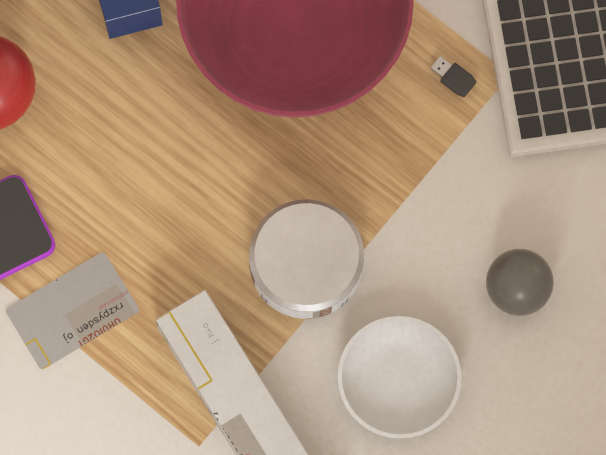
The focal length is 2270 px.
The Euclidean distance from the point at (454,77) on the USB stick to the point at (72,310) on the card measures 0.3m.
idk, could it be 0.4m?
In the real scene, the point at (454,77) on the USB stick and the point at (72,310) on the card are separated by 0.3m, point to point.
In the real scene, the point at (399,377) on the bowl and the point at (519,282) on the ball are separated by 0.1m, point to point.
